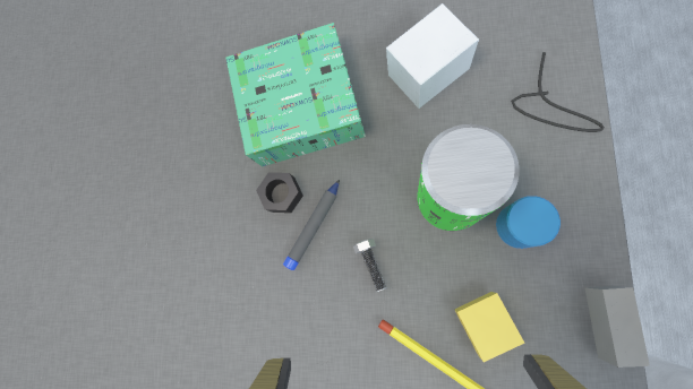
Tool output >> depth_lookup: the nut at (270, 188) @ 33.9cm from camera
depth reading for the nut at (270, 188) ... 33.9cm
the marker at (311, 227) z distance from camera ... 32.5cm
